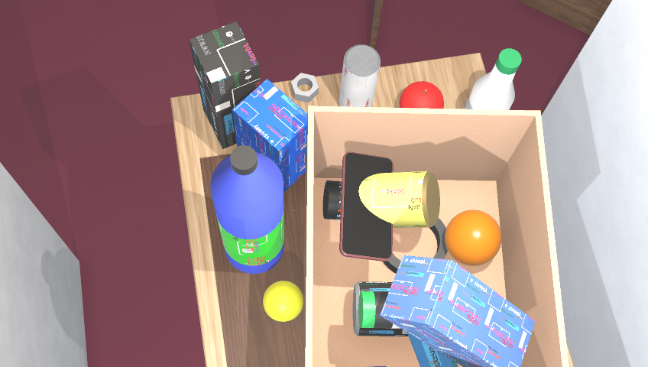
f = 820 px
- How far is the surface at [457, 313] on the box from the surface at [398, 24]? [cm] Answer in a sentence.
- Going straight from the surface at [457, 313] on the box to the surface at [398, 24] covers 143.6 cm.
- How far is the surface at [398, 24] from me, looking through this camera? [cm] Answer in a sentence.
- The depth of the surface at [398, 24] is 223.6 cm.
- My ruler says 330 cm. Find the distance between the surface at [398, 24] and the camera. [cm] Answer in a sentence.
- The surface at [398, 24] is at a depth of 330 cm.
